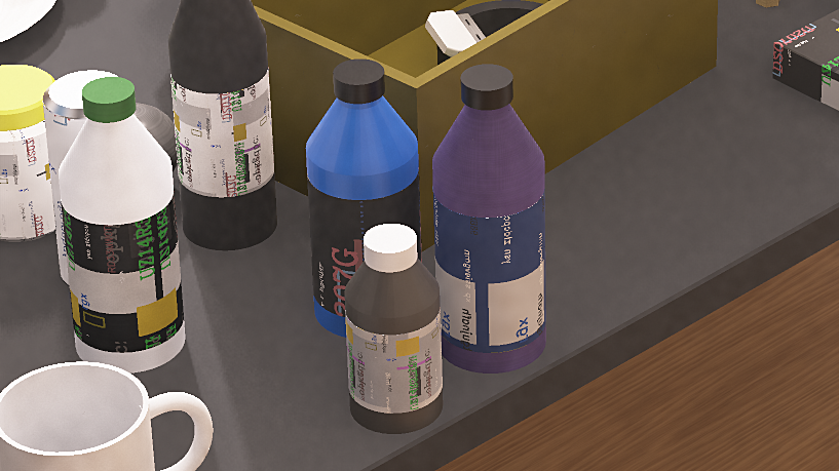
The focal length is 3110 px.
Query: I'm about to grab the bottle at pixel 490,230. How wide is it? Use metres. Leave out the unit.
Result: 0.06
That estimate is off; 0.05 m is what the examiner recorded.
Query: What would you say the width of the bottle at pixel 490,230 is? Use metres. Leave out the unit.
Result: 0.05
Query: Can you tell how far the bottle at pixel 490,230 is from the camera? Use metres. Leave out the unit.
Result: 1.41
